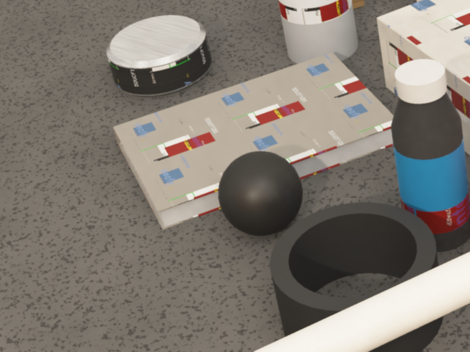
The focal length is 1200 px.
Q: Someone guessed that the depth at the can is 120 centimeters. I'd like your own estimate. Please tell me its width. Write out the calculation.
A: Distance from the camera ~ 99.2 cm
Edge pixels: (110, 68), (208, 44)
Apparent span = sqrt((208 - 110)**2 + (68 - 44)**2) = 101 px
Physical span = distance from the camera * apparent span / focal length = 99.2 * 101 / 1200 = 8.3 cm
